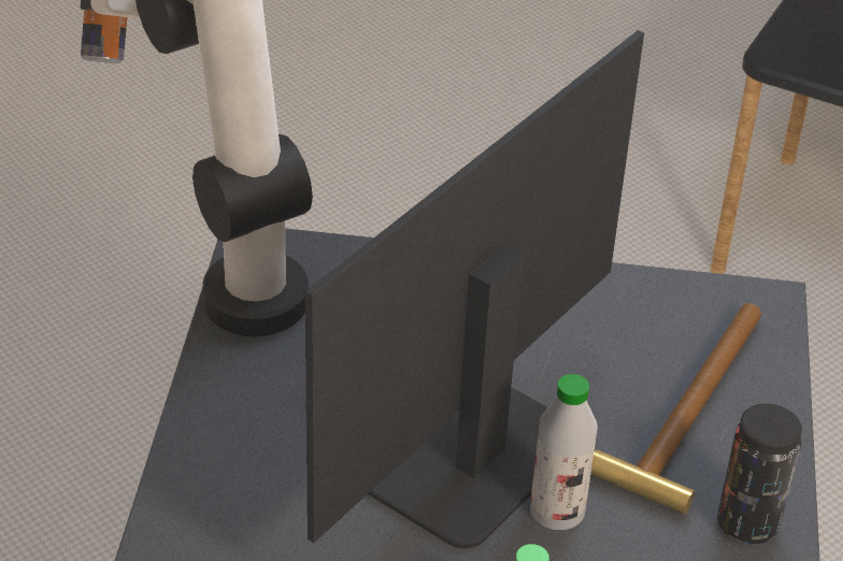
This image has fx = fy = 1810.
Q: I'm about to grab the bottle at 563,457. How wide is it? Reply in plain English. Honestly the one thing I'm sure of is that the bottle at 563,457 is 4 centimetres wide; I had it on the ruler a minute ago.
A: 4 centimetres
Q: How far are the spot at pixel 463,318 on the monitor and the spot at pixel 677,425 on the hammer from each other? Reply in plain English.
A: 23 centimetres
